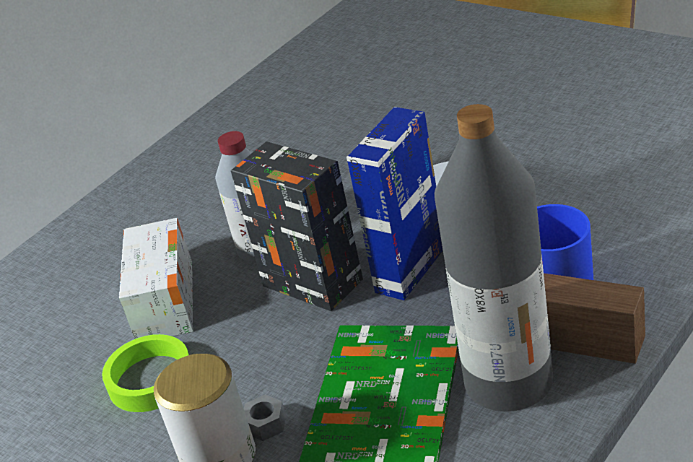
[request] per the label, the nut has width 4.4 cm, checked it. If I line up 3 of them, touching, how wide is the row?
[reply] 13.2 cm
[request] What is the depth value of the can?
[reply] 124.2 cm
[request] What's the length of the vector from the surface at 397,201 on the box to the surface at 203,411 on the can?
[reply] 37.1 cm
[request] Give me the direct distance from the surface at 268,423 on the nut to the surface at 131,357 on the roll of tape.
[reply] 24.8 cm
